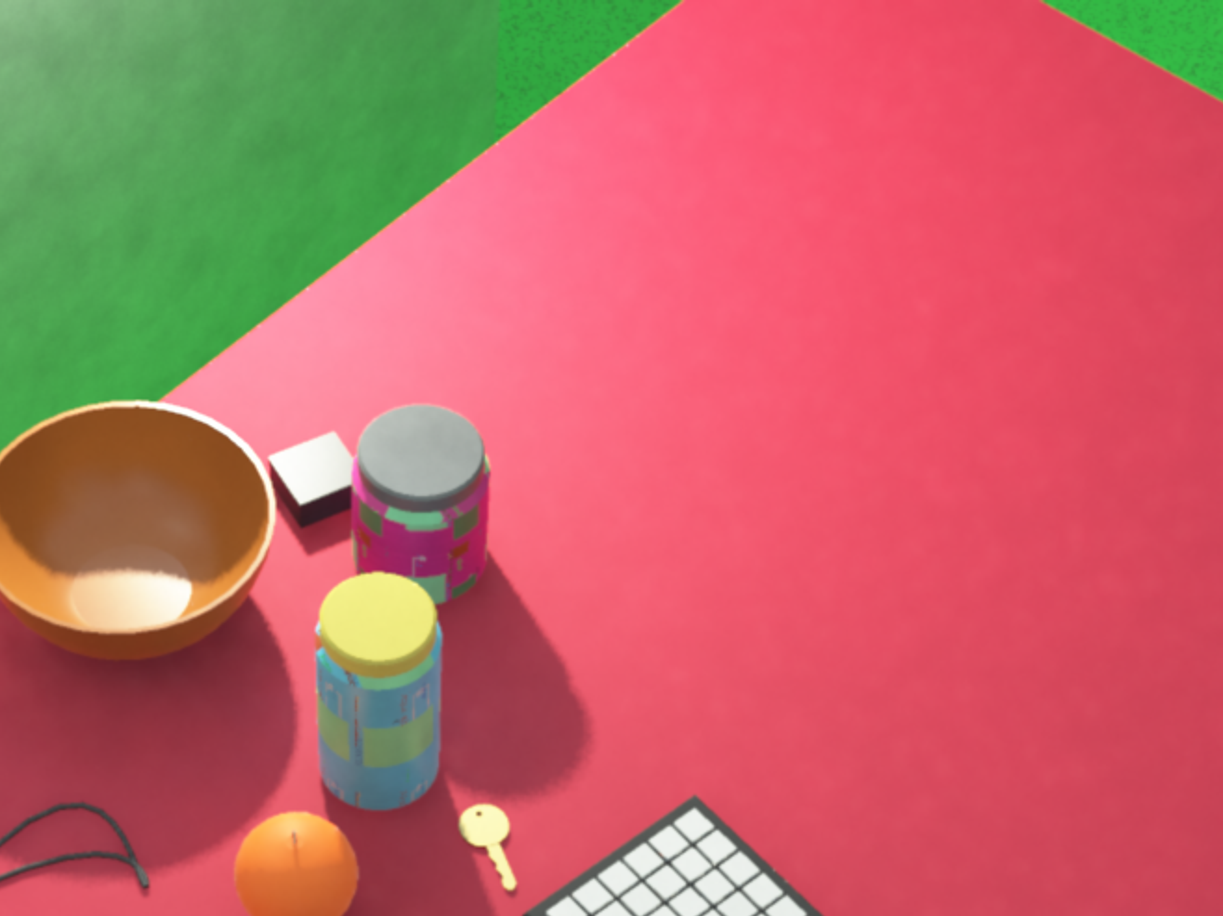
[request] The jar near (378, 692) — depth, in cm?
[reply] 167 cm
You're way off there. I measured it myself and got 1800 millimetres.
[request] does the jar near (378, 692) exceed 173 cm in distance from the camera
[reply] Yes
